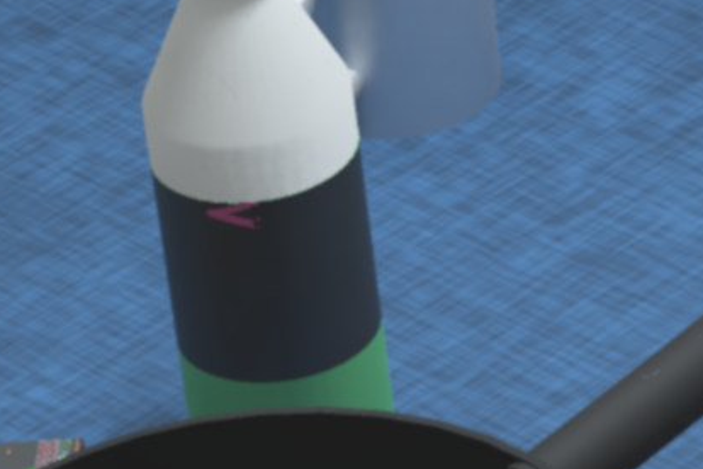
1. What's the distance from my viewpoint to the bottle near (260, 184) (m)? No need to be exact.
2 meters
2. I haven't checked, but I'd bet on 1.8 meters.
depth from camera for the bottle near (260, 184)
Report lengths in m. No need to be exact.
2 meters
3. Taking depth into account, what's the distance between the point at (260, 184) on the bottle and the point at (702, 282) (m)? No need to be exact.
0.2 meters
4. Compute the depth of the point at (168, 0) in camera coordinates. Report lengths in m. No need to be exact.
2.3 meters
